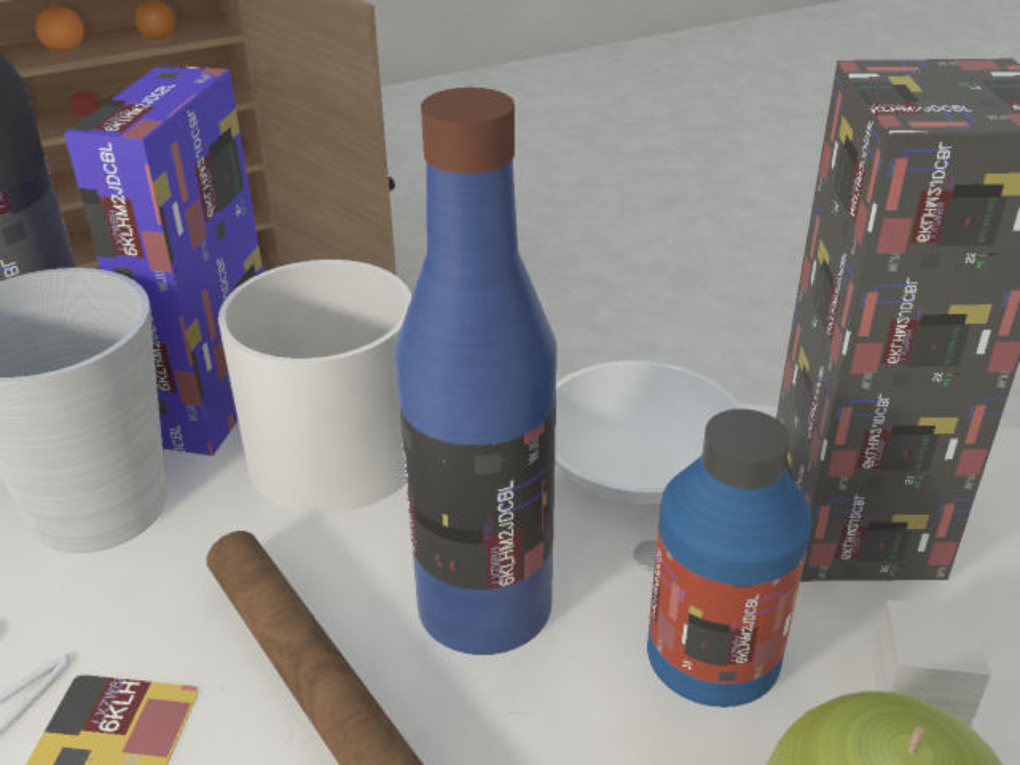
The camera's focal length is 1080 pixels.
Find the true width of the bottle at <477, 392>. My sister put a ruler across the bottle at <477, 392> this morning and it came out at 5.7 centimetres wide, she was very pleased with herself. 5.7 centimetres
